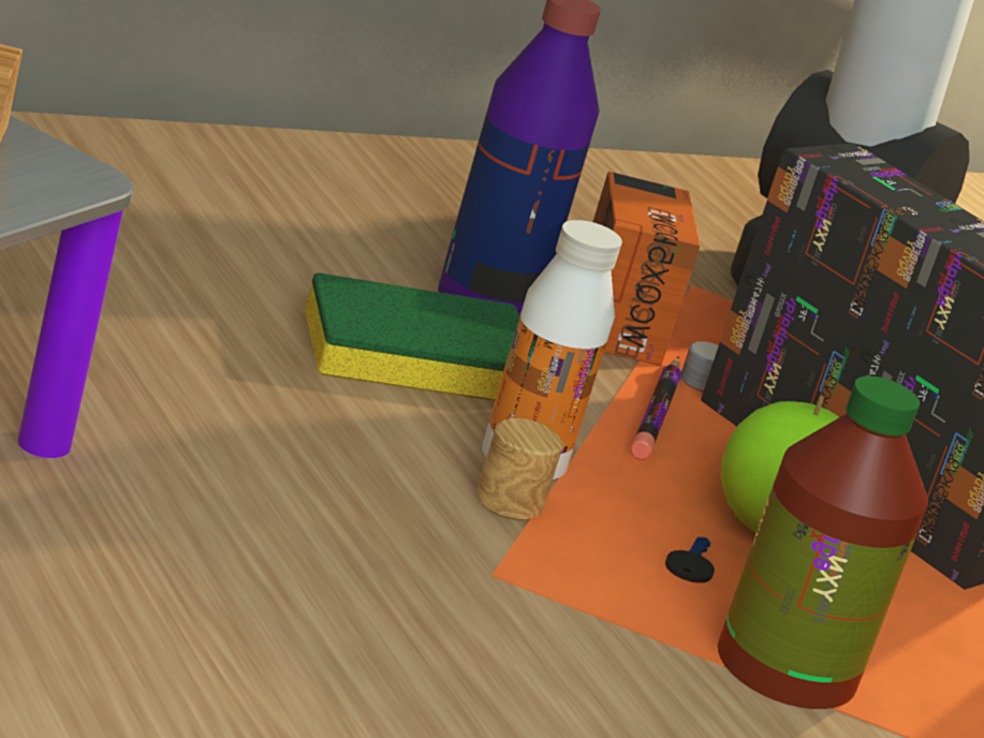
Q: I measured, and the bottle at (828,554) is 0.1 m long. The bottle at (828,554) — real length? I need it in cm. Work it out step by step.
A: Physical span = 10.0 cm (from the question)
No estimate is needed, so the answer is 10.0 cm.
